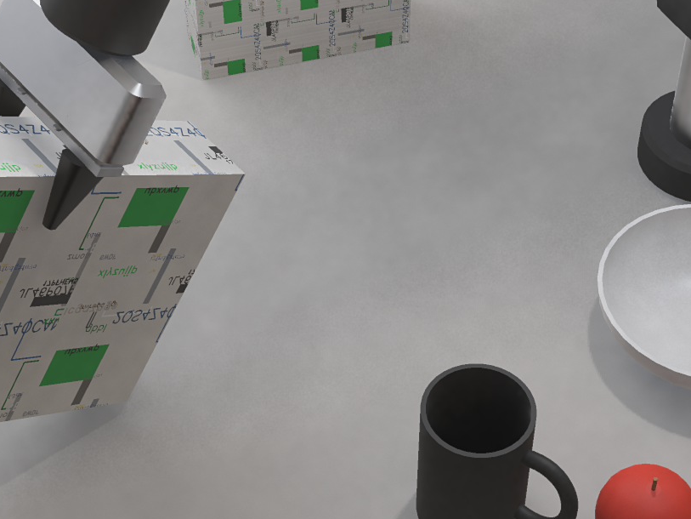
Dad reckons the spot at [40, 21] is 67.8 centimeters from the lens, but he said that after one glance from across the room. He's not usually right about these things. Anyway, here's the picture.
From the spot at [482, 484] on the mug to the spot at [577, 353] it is 18.4 centimeters.
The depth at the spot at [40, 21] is 86.1 centimeters.
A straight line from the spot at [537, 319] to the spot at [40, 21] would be 41.8 centimeters long.
